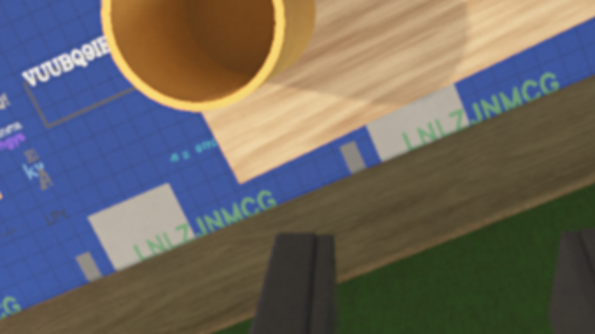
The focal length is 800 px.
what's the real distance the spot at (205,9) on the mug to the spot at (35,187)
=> About 13.8 cm.
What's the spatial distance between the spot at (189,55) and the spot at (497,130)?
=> About 78.3 cm.
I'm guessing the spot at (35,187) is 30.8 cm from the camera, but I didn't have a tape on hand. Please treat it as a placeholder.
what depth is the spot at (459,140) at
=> About 111.4 cm.
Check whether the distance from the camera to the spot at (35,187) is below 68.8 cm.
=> Yes.
